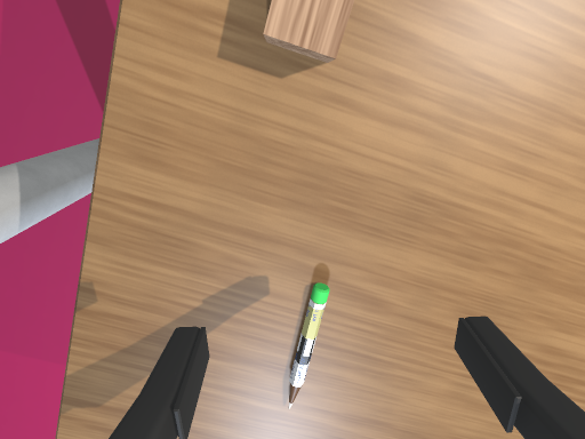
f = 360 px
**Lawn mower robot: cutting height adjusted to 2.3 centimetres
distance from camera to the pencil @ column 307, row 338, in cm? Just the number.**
22.3

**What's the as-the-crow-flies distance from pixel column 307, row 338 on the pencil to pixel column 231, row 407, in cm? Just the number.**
8.3

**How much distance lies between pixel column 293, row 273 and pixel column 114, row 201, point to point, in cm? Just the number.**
10.8

